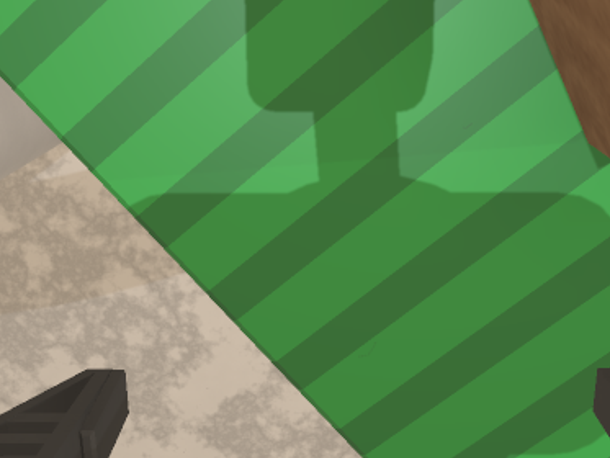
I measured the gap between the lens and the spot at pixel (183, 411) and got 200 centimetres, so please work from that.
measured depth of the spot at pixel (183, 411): 200 centimetres
